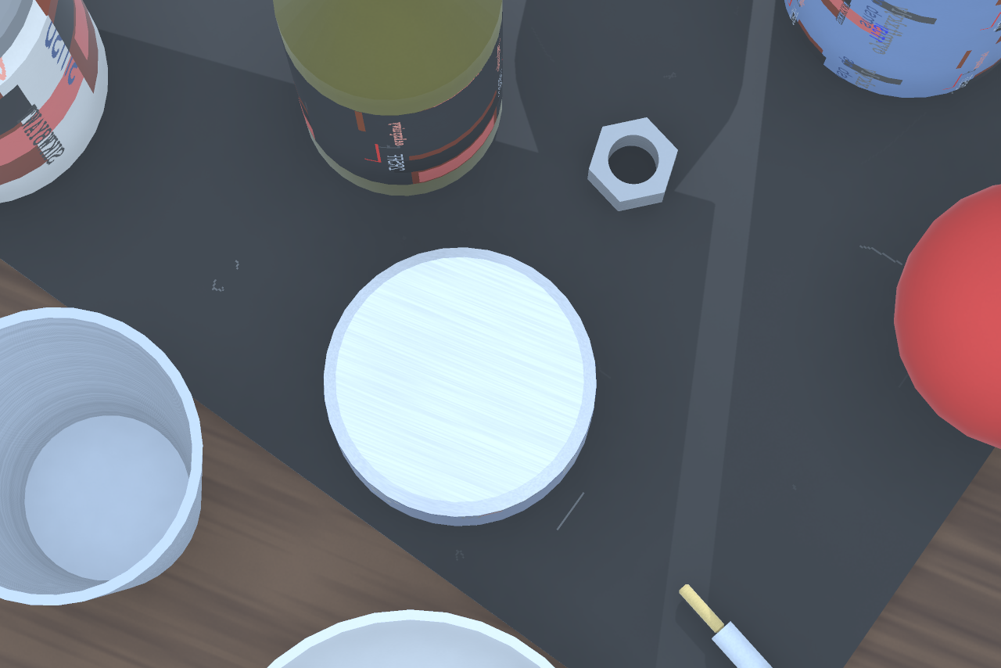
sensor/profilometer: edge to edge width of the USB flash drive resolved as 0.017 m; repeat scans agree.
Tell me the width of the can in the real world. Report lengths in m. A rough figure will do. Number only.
0.08
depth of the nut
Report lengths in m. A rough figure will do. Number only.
0.81
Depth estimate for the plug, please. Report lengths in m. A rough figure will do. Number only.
0.78
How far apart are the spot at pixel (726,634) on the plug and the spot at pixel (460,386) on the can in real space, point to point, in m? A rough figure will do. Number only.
0.12
